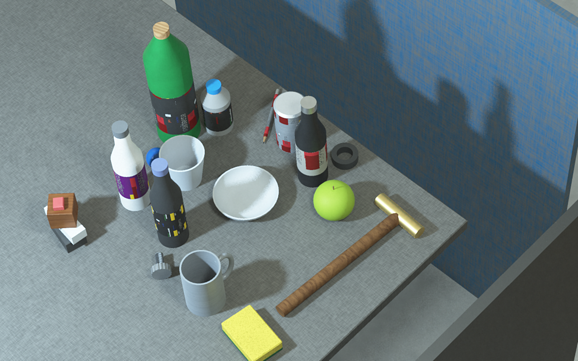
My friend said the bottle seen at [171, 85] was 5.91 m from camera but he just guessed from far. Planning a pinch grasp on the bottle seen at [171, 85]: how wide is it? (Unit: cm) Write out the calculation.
Depth ~ 292.4 cm
Opposite edges: (148, 84), (192, 77)
Apparent span = sqrt((192 - 148)**2 + (84 - 77)**2) = 45 px
Focal length ~ 1530 px
True span = depth * apparent span / focal length = 292.4 * 45 / 1530 = 8.6 cm
